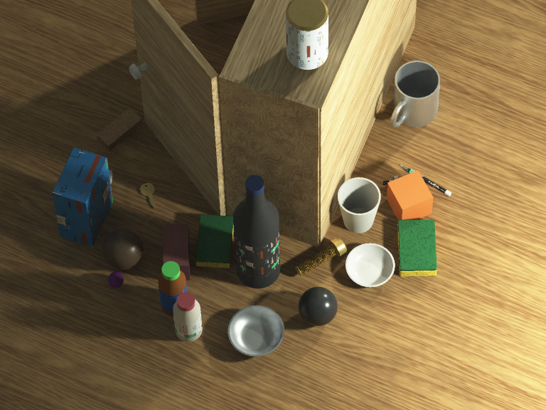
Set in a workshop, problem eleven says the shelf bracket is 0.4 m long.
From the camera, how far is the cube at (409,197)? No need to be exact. 4.3 m
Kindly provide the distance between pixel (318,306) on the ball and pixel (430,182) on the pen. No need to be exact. 0.3 m
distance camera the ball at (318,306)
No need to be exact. 4.2 m
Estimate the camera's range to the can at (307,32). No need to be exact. 3.9 m
